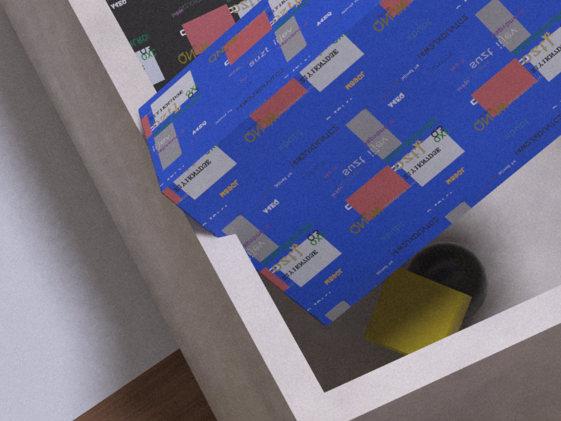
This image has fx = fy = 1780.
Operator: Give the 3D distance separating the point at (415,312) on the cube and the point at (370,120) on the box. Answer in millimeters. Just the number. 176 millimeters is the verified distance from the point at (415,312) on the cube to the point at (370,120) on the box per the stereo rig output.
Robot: 176
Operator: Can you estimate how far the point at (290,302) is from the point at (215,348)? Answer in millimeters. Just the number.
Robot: 138
